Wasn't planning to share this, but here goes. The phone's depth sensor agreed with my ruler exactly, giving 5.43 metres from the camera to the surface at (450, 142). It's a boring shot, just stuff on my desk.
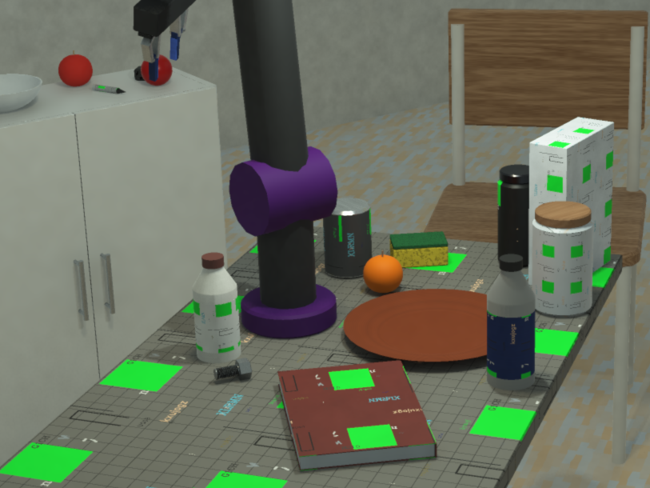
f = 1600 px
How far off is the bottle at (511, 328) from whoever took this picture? That's 2.05 metres.
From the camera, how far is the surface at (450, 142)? The camera is 5.43 metres from the surface at (450, 142).
